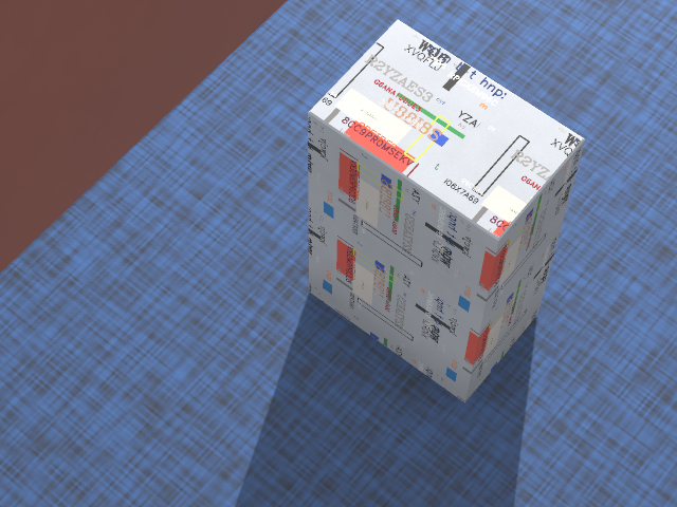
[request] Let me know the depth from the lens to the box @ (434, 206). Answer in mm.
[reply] 654 mm
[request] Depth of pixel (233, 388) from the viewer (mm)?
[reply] 785 mm
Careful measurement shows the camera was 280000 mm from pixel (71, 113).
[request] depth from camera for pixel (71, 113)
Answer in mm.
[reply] About 1049 mm, going by the photo. Is 280000 mm a typo?
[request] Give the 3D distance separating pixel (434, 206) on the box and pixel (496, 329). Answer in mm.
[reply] 106 mm
